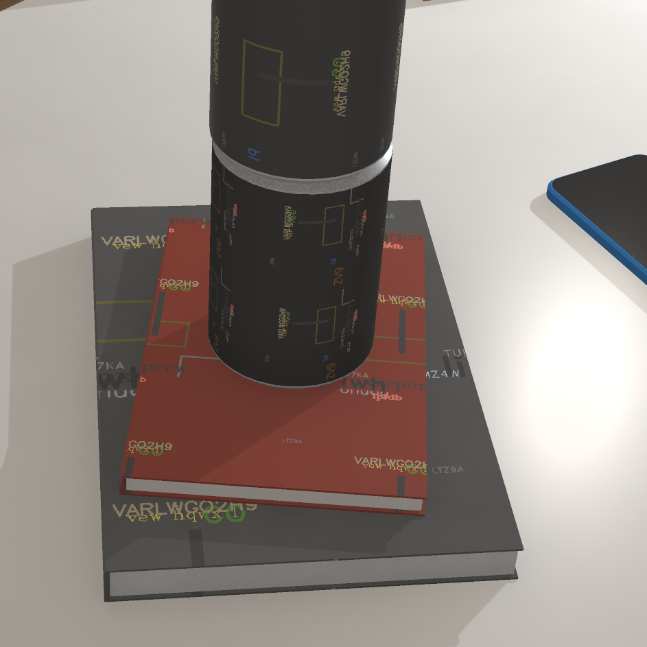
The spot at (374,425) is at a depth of 71 cm.
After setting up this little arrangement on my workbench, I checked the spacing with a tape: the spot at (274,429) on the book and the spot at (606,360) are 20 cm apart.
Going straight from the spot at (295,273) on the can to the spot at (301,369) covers 6 cm.
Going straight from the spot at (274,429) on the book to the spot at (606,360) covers 20 cm.
